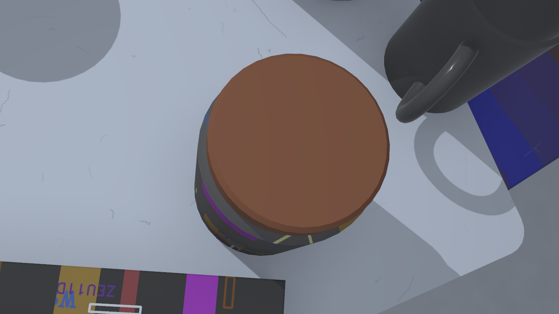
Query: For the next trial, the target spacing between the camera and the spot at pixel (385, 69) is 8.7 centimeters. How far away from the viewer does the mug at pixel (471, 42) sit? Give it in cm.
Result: ~24.8 centimeters
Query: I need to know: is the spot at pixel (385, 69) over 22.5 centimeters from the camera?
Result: yes
